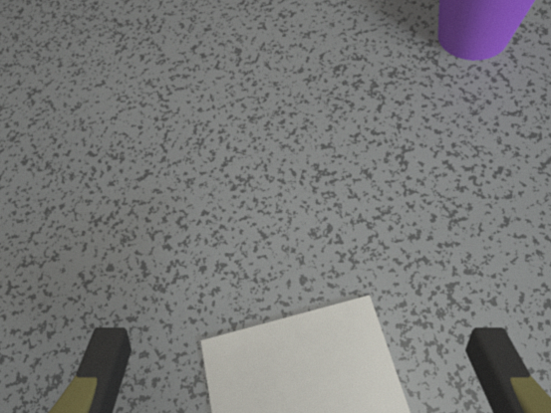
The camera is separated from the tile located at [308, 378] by 24 centimetres.
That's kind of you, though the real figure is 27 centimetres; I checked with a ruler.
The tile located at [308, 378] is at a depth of 27 centimetres.
